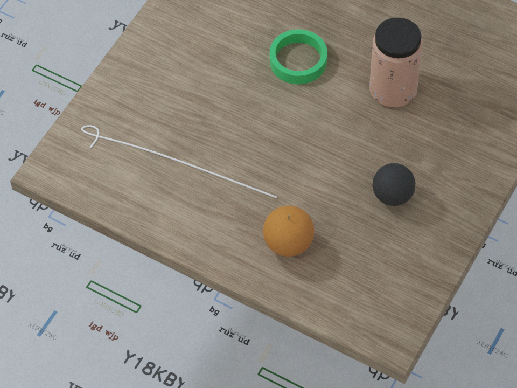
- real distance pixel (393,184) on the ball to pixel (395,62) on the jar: 19 cm.
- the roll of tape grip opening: 9 cm.
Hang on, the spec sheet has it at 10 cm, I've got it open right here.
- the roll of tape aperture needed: 10 cm.
